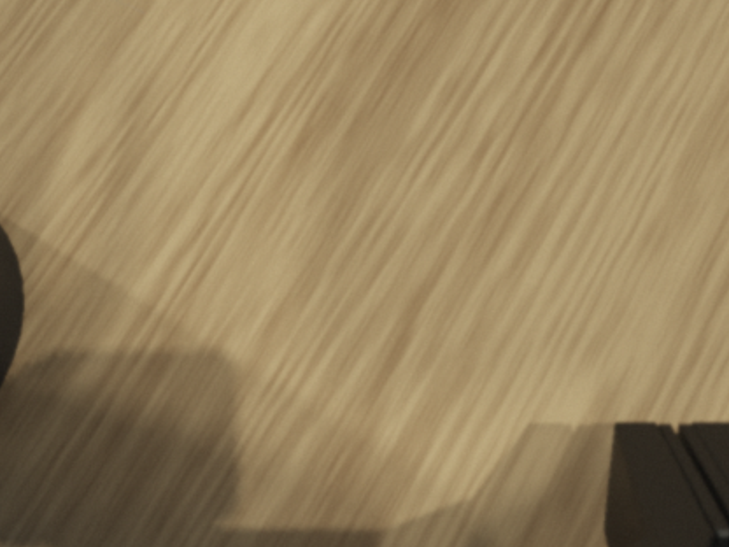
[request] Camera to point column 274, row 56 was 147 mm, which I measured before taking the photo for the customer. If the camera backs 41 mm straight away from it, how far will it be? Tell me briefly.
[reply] Going by the figure you gave, it's 188 mm.
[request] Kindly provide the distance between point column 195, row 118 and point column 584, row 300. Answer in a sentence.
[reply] In the real scene, point column 195, row 118 and point column 584, row 300 are separated by 92 mm, point to point.
